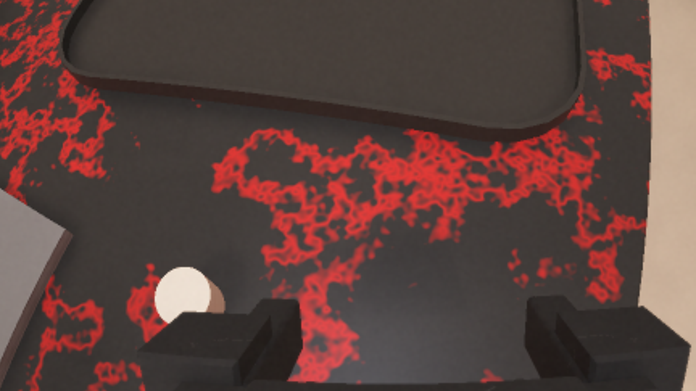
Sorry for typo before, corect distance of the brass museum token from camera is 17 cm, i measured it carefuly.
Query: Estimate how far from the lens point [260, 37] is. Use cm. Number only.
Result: 23.6
